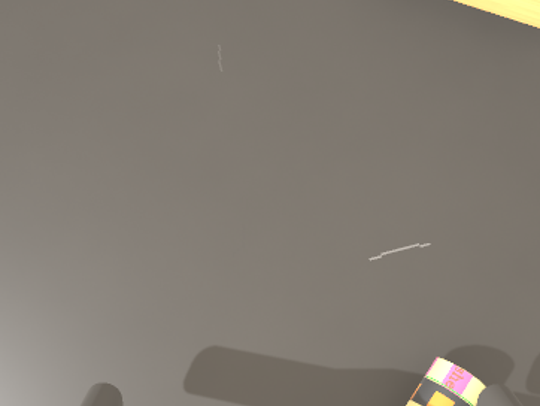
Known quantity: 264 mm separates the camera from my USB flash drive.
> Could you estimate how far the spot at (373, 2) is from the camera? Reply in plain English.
225 mm or so.
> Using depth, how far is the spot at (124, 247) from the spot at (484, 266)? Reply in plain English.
Estimated: 130 mm.
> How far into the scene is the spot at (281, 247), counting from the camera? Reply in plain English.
199 mm, roughly.
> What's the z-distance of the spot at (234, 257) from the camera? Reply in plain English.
The depth is 198 mm.
